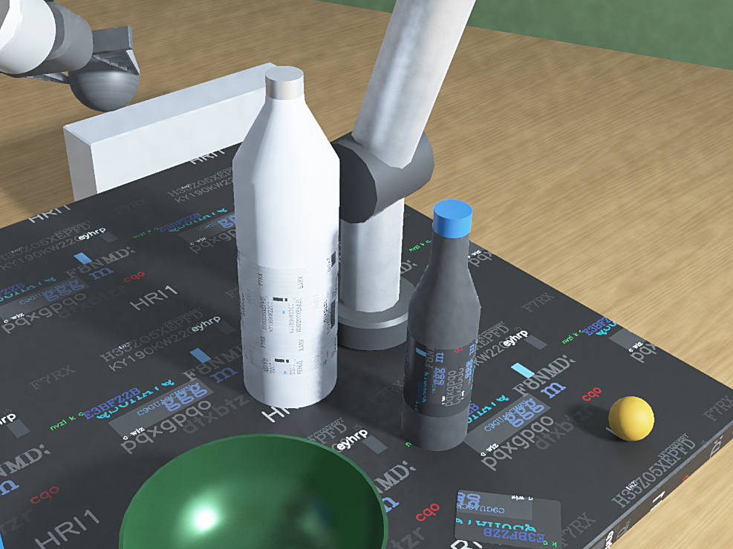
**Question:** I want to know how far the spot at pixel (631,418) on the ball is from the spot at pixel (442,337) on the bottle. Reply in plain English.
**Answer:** Straight-line distance, the spot at pixel (631,418) on the ball to the spot at pixel (442,337) on the bottle: 19.9 centimeters.

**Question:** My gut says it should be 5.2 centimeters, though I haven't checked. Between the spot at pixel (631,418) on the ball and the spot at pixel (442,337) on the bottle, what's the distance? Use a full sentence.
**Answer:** The direct distance between the spot at pixel (631,418) on the ball and the spot at pixel (442,337) on the bottle works out to 19.9 centimeters.

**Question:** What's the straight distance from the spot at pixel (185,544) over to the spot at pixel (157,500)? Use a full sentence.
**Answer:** From the spot at pixel (185,544) to the spot at pixel (157,500) it is 4.3 centimeters.

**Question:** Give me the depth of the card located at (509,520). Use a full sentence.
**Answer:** The card located at (509,520) sits 83.3 centimeters from the camera.

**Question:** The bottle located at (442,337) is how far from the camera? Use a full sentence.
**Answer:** The bottle located at (442,337) is at a depth of 82.6 centimeters.

